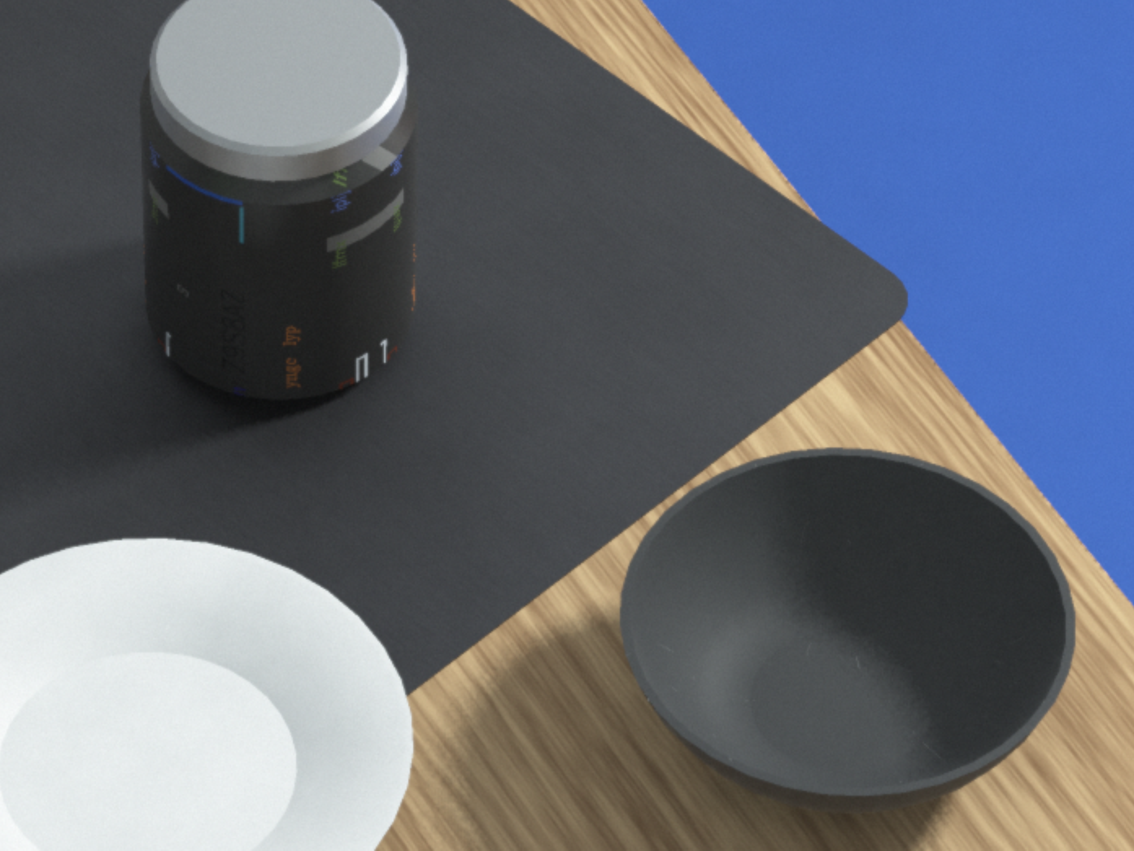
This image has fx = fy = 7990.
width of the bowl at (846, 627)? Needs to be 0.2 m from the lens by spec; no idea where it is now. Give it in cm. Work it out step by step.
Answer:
Depth ≈ 238.9 cm
Edge pixels: (622, 630), (1074, 630)
Size in the image = 1074 − 622 = 452 px
Physical size = depth × size in the image ÷ focal length = 238.9 × 452 ÷ 7990 = 13.5 cm
